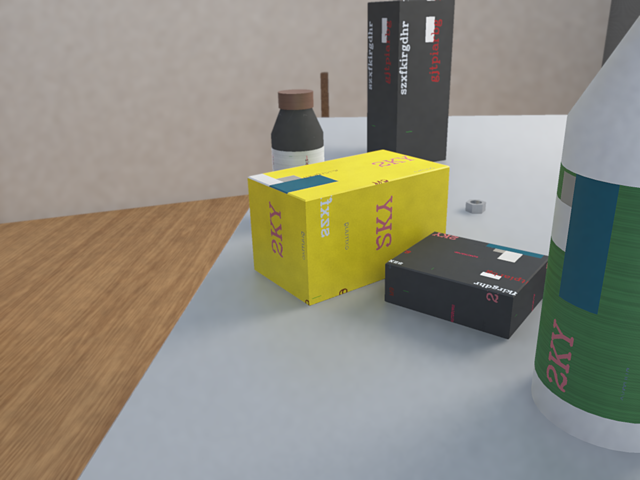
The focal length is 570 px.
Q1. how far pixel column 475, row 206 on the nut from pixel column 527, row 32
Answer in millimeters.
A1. Around 3413 mm, point to point.

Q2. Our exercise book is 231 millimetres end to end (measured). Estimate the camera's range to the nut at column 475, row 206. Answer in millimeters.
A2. Somewhere near 524 mm.

